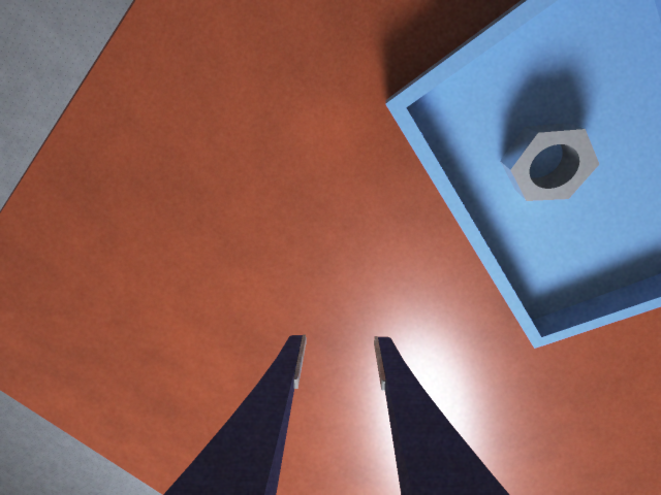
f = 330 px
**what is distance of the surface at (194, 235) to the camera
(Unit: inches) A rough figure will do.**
9 inches

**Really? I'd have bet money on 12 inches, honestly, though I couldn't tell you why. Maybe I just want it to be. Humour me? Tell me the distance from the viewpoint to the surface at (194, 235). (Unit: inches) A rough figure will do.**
9 inches

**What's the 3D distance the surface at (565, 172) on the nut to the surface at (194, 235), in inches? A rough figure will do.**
9 inches

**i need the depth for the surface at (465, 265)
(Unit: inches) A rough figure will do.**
8 inches

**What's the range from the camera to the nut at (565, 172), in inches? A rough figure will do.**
6 inches

